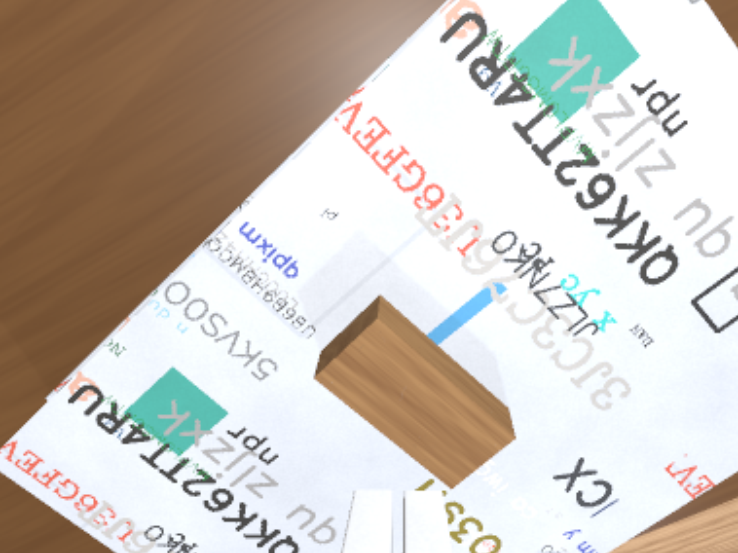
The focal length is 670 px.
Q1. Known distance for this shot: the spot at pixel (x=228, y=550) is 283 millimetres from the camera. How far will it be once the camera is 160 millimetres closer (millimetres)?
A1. 123 millimetres

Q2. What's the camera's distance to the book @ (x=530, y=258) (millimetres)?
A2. 227 millimetres

